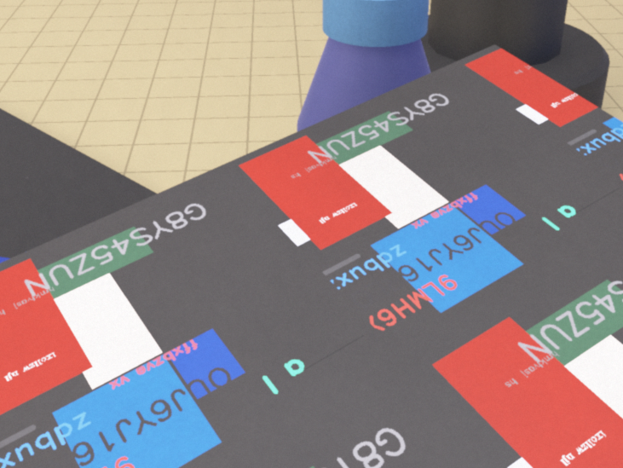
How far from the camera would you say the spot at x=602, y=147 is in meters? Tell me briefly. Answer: 0.162 m from the camera.
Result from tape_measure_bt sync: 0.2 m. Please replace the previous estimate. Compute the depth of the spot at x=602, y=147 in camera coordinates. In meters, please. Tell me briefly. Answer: The stated value is 0.2 m.
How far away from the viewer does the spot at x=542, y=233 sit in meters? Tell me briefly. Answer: That's 0.18 m.
